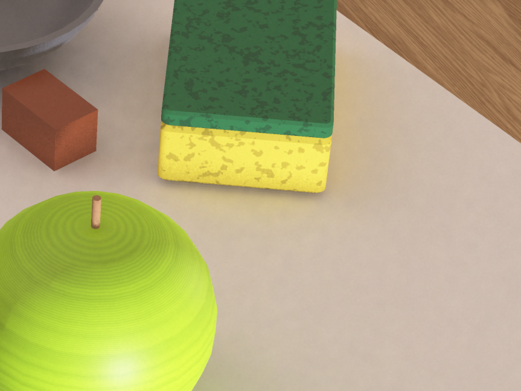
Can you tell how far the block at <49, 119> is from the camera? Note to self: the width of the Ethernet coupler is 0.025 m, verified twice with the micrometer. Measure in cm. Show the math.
Real size ≈ 2.5 cm
Opposite edges: (26, 148), (72, 90)
Size in the image = sqrt((72 - 26)^2 + (148 - 90)^2) = 74 px
Focal length ≈ 2410 px
Distance from the camera = focal length * real size / size in the image = 2410 * 2.5 / 74 = 81.4 cm
